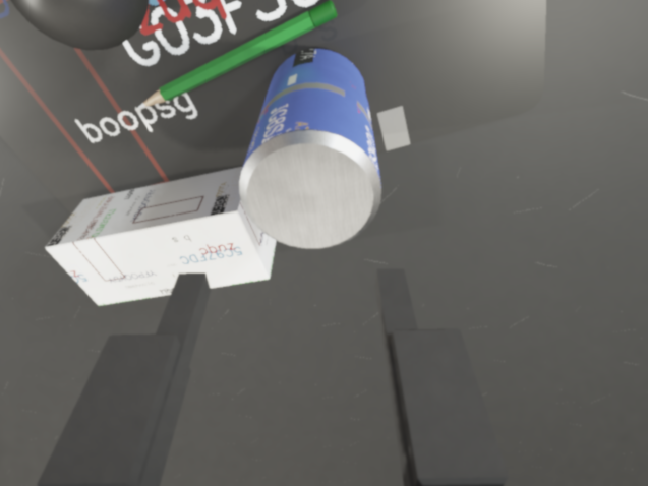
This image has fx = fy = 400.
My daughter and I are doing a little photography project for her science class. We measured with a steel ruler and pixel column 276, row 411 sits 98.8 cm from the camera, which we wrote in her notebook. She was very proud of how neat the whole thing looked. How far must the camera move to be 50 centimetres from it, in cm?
48.8 centimetres
